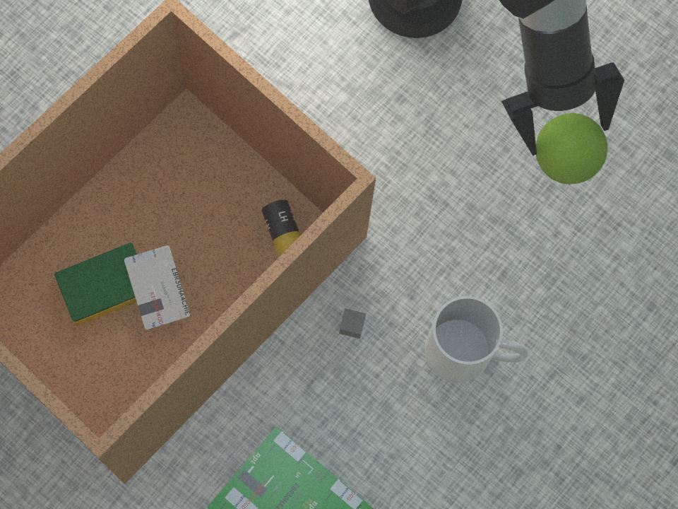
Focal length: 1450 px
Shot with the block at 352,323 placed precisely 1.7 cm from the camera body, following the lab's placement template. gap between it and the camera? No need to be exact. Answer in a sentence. That 1.7 cm doesn't fit this picture. I'd estimate 1.7 m.
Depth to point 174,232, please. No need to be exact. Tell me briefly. Roughly 1.7 m.
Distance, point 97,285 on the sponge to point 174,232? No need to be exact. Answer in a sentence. It's about 0.1 m.
